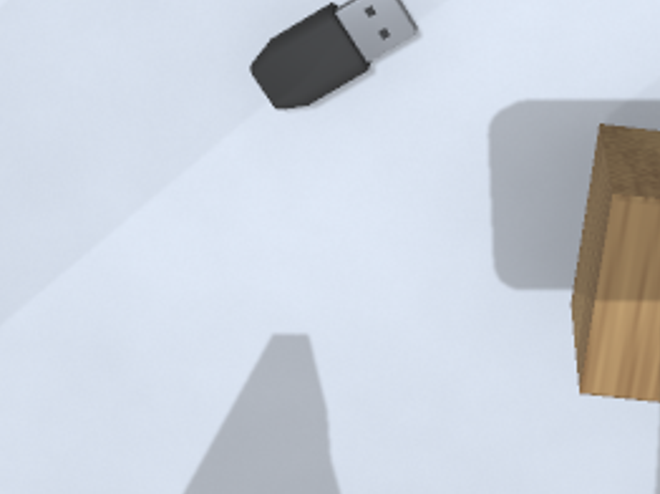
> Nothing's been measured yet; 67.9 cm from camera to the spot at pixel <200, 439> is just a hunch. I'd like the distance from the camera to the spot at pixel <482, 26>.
29.5 cm.
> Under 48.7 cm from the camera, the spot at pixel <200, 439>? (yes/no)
Yes.
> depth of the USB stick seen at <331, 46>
29 cm.
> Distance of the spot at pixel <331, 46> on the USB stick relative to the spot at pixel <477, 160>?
4.1 cm.
